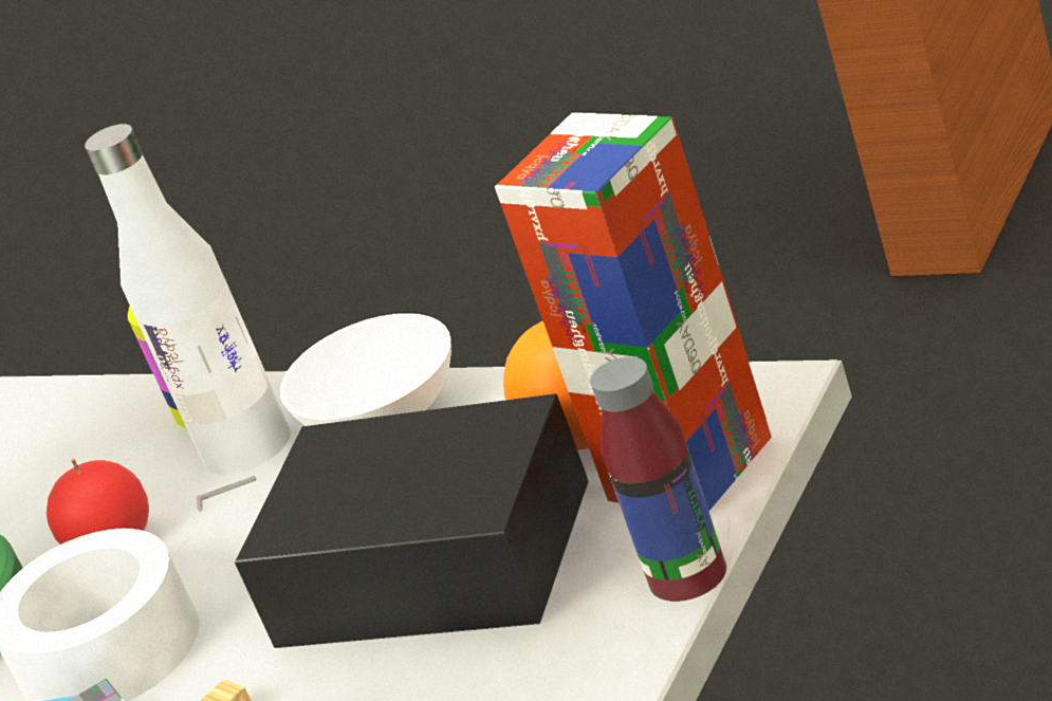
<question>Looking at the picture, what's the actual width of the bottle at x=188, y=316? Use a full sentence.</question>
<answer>Width-wise, the bottle at x=188, y=316 comes in at 6 cm.</answer>
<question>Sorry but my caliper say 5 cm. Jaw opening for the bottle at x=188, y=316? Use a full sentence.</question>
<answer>The width across the bottle at x=188, y=316 works out to 5 cm.</answer>
